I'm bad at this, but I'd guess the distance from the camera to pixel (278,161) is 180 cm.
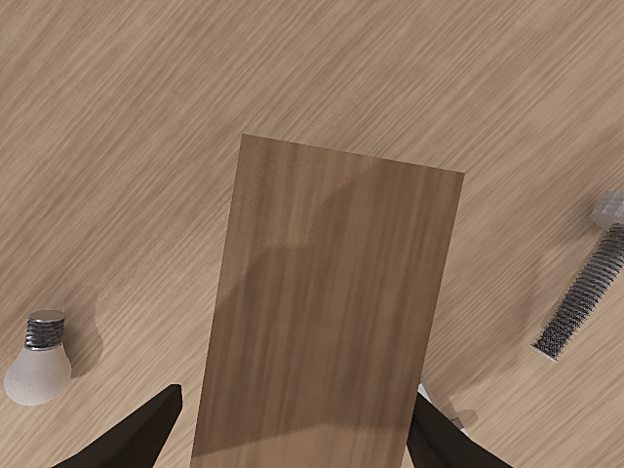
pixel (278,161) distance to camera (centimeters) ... 8
